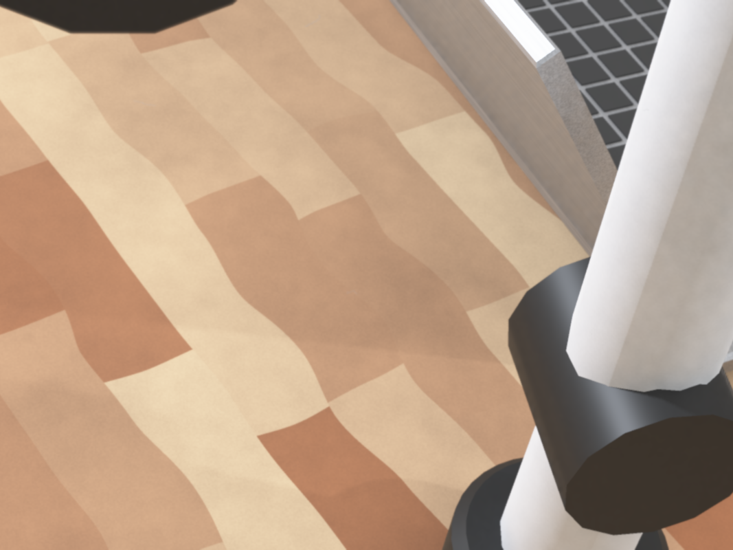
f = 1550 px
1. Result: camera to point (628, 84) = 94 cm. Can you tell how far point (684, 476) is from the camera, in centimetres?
It's 57.1 cm away.
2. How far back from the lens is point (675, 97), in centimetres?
The camera is 46.9 cm from point (675, 97).
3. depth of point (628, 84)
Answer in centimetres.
The answer is 94 cm.
